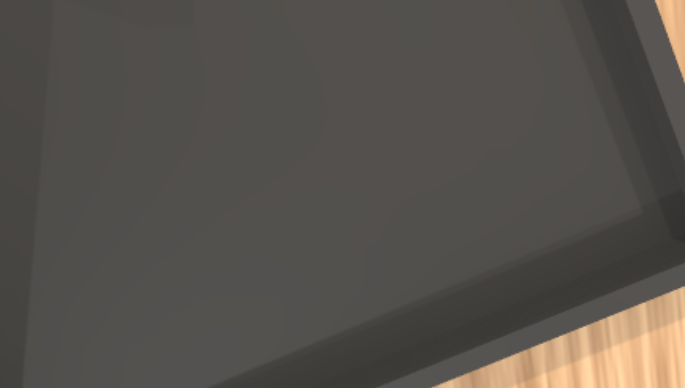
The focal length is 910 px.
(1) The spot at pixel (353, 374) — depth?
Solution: 218mm
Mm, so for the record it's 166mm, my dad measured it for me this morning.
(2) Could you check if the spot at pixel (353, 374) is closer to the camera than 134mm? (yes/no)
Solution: no
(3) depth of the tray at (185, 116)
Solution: 153mm
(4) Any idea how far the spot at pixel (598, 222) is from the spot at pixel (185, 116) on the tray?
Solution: 73mm
